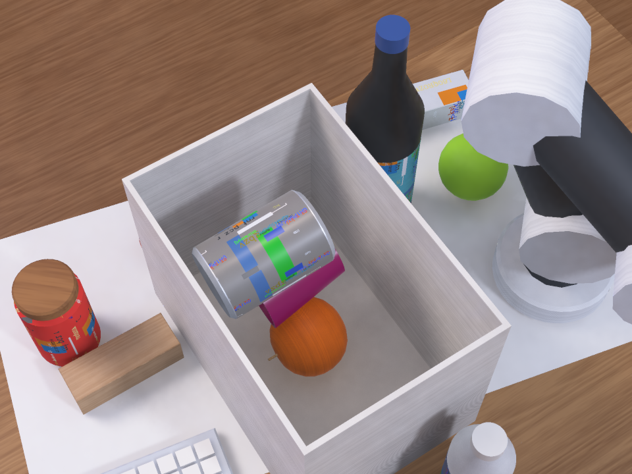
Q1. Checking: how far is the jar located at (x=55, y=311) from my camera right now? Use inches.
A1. 37 inches.

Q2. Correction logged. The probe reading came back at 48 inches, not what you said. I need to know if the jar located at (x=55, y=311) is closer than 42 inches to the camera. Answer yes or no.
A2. No.

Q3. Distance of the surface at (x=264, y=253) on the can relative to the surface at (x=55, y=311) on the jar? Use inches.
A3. 11 inches.

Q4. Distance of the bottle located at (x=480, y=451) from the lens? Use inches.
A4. 43 inches.

